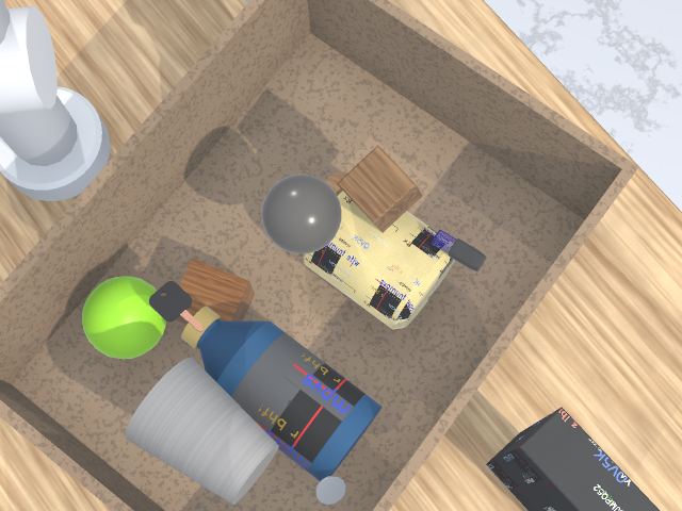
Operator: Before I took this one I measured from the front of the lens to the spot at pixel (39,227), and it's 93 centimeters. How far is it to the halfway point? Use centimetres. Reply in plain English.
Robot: Going by the figure you gave, it's 46.5 centimetres.
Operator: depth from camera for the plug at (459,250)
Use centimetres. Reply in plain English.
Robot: It's 81 centimetres away.
